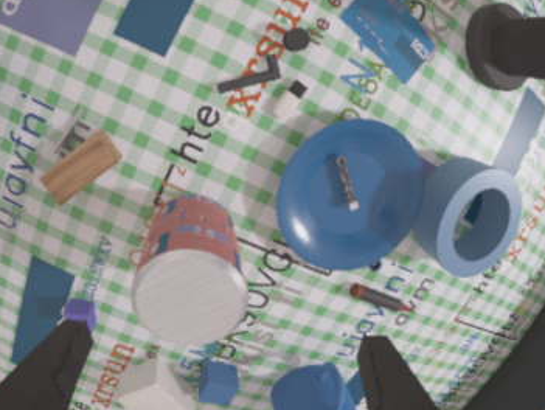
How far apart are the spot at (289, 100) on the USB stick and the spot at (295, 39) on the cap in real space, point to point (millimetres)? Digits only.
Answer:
49
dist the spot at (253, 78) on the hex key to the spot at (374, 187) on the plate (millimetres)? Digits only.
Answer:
147
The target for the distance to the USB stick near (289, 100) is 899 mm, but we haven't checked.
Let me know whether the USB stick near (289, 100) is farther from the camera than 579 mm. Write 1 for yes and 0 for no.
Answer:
0
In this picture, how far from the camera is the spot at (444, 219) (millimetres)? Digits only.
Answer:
307
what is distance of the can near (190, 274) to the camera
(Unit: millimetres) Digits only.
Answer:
212
